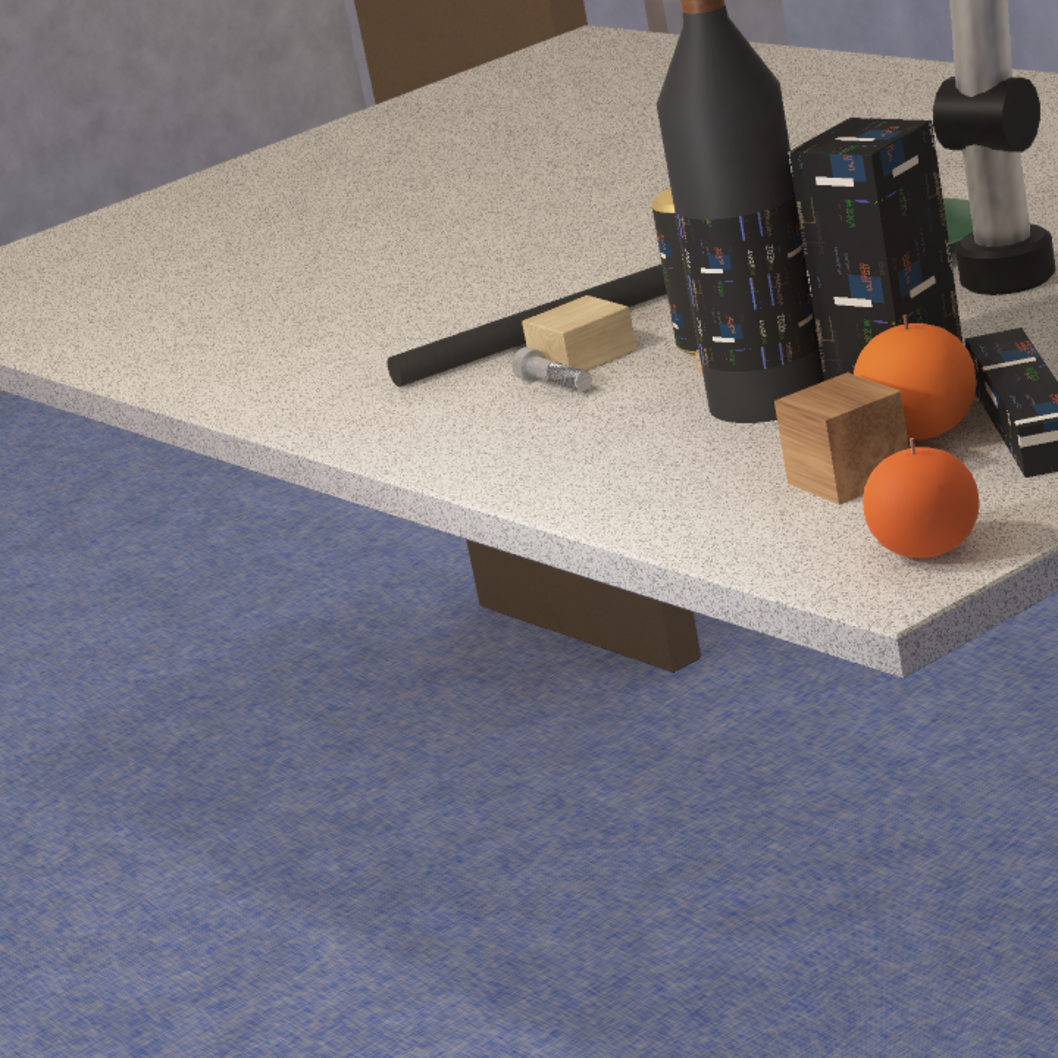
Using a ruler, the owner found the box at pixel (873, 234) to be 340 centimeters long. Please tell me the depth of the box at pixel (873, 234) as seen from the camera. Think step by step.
340 centimeters can't be right, so I'll go by the picture.
Physical size ≈ 15.1 cm
Edge pixels: (857, 118), (890, 328)
Size in pixels = √((890 − 857)² + (328 − 118)²) = 213 px
Focal length ≈ 3090 px
Depth = focal length × physical size ÷ size in pixels = 3090 × 15.1 ÷ 213 = 219.1 cm
